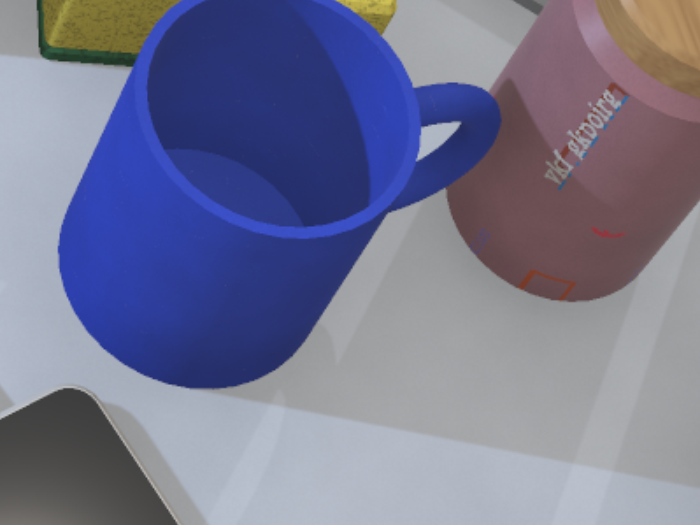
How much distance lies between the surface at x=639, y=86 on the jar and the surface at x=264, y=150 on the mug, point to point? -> approximately 0.116m
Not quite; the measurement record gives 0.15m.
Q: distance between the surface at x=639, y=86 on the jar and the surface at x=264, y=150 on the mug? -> 0.15m
